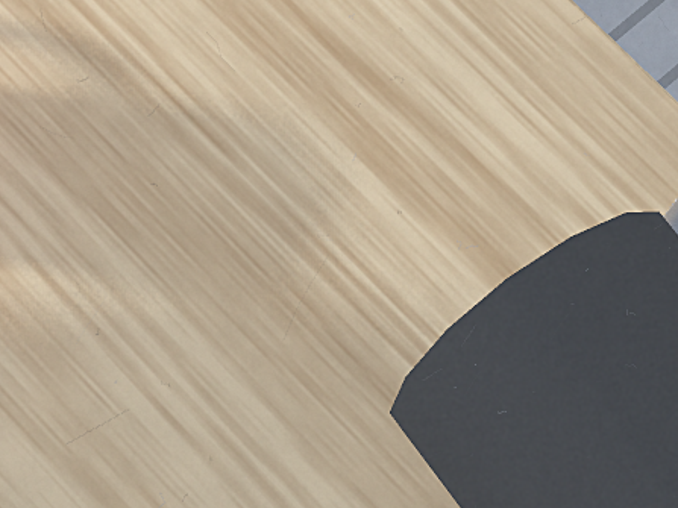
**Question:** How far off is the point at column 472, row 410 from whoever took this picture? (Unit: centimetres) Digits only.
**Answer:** 112.1

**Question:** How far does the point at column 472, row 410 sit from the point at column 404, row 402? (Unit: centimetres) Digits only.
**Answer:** 2.9

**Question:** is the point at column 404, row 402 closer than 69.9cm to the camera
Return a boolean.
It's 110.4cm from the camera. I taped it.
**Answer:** False

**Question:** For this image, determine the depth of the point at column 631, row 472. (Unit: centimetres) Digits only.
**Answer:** 106

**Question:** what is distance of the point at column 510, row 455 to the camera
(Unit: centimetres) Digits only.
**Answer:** 107.7

